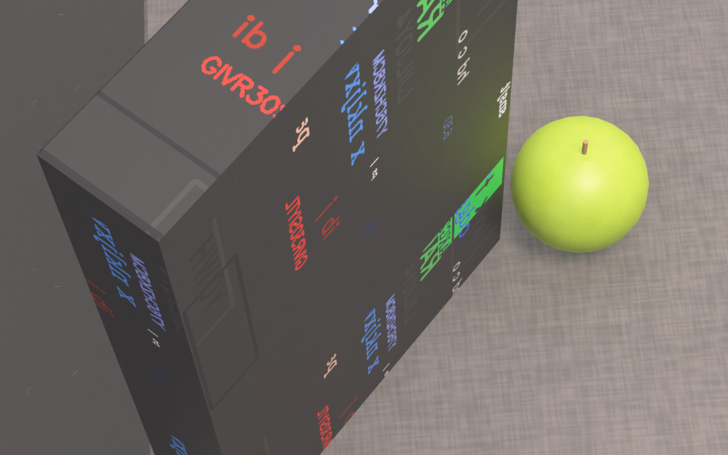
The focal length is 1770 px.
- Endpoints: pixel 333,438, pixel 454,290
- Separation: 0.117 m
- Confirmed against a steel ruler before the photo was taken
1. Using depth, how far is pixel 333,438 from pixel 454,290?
It comes to 0.117 m.
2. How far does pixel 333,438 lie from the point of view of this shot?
Depth: 1.029 m.
